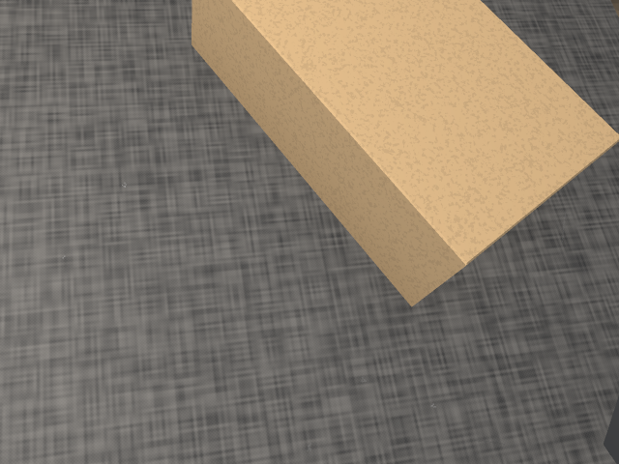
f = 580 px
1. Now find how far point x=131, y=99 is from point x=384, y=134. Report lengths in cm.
15.4 centimeters.
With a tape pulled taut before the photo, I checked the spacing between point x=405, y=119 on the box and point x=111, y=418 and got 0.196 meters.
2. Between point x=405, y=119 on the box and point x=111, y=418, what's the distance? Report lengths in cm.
19.6 centimeters.
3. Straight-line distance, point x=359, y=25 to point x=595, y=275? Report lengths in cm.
19.7 centimeters.
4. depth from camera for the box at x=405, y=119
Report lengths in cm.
27.8 centimeters.
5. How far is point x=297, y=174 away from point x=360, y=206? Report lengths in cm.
5.2 centimeters.
